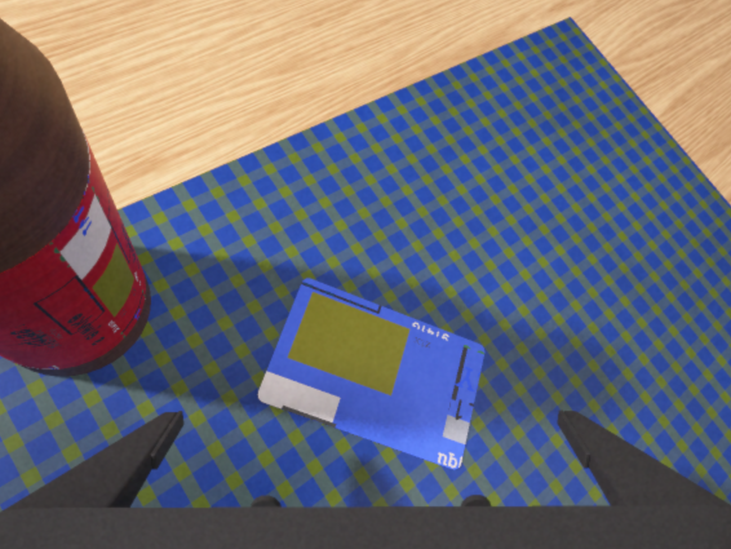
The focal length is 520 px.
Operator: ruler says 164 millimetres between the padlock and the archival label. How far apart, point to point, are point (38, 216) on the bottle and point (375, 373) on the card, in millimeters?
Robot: 143
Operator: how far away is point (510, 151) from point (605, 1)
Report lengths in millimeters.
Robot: 158
